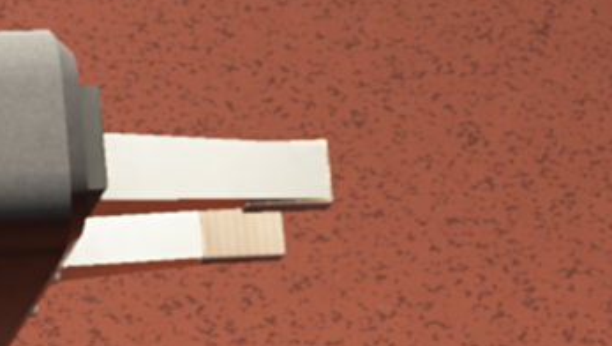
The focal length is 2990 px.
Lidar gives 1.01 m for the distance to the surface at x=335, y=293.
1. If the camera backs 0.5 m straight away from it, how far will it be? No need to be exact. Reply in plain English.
That would be 1.51 m.
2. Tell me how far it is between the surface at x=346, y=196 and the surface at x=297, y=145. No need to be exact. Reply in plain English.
The Euclidean distance from the surface at x=346, y=196 to the surface at x=297, y=145 measures 0.5 m.
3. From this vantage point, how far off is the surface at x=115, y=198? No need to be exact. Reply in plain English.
Relative to the camera, the surface at x=115, y=198 sits at a depth of 0.53 m.
